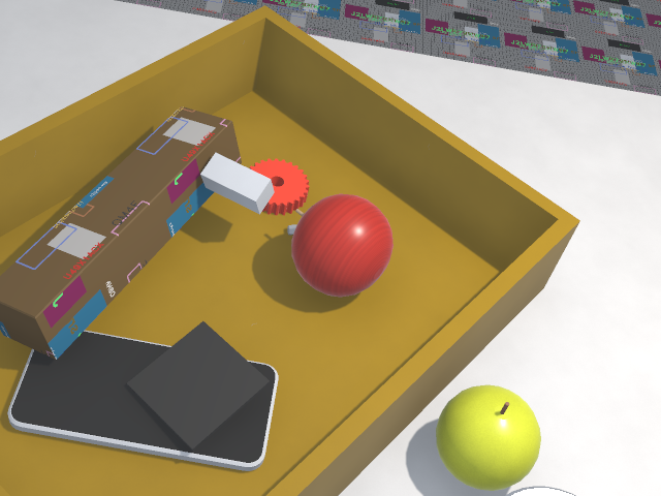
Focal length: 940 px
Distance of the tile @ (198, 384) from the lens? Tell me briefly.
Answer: It's 570 mm away.
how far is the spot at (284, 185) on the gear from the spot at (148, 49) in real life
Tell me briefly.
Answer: Roughly 199 mm in a straight line.
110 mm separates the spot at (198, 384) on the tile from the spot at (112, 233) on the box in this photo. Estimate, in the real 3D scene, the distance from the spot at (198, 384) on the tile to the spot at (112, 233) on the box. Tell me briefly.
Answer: It comes to 110 mm.
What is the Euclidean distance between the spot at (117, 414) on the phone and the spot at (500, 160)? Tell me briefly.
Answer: I get 389 mm.
